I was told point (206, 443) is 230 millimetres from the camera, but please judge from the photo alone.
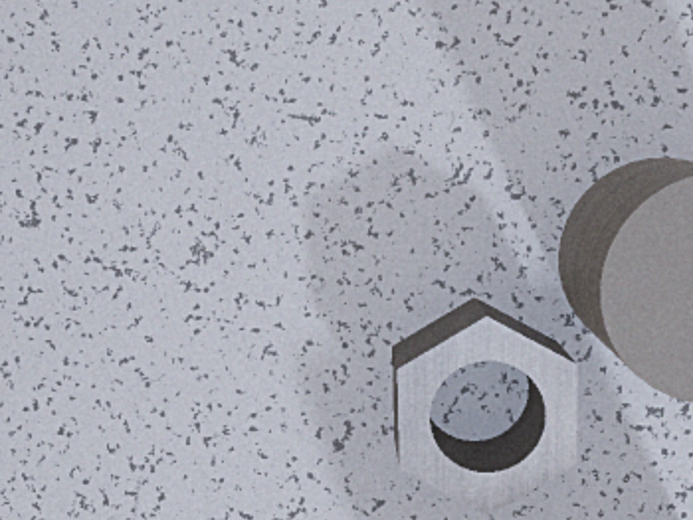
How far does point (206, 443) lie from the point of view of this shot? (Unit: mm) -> roughly 248 millimetres
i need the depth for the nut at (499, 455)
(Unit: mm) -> roughly 237 millimetres
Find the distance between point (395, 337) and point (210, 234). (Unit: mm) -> roughly 49 millimetres
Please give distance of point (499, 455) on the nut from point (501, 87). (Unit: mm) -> roughly 83 millimetres
